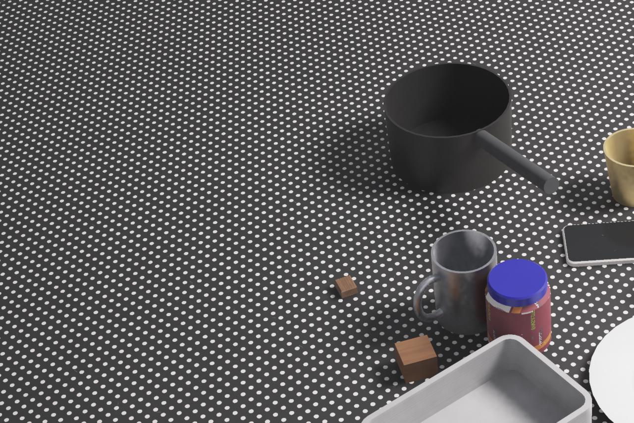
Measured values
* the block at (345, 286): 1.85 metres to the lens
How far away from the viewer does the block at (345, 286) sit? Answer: 1.85 metres
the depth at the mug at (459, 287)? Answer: 1.73 metres
